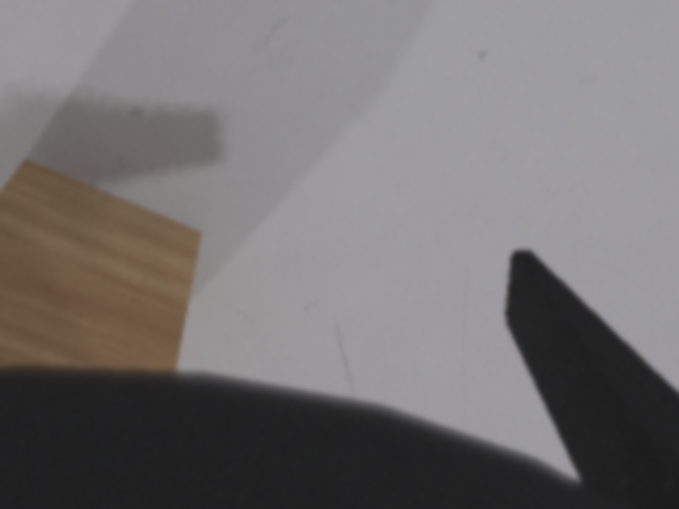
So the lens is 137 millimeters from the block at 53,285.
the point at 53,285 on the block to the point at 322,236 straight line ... 67 millimeters.
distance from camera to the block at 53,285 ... 137 millimeters.
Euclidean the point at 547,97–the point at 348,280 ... 64 millimeters.
